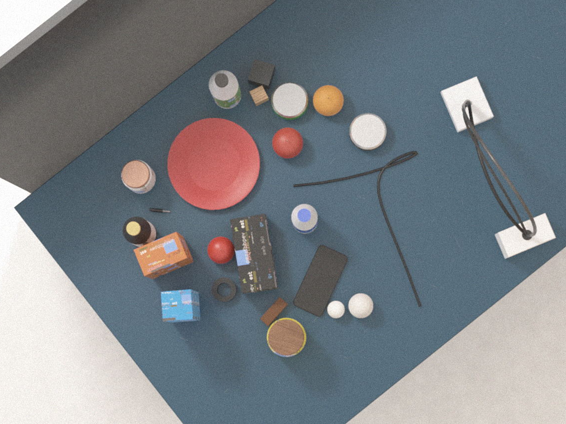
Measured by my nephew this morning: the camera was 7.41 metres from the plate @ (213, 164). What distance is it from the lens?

7.41 metres

